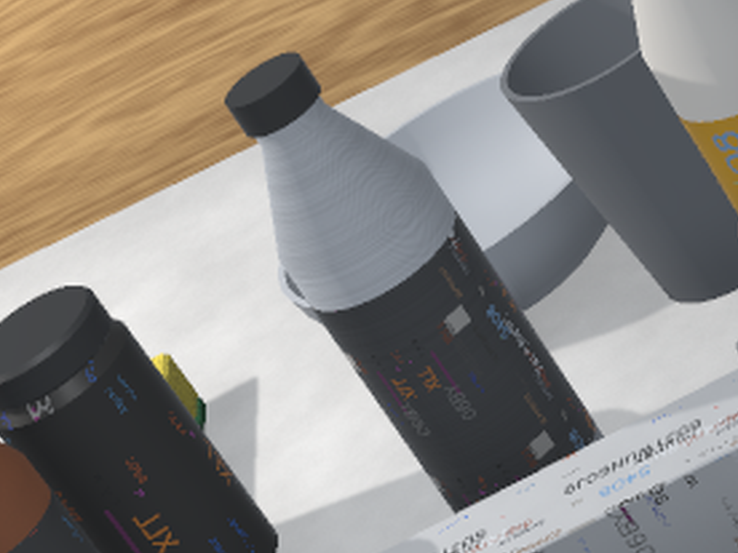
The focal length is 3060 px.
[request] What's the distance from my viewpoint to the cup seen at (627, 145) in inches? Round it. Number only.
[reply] 43
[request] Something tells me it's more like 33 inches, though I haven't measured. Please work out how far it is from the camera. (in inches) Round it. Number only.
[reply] 43
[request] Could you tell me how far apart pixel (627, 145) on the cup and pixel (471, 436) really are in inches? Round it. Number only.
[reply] 5
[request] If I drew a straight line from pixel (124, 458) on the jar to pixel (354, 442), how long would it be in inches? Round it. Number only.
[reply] 5
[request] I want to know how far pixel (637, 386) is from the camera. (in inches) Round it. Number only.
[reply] 44
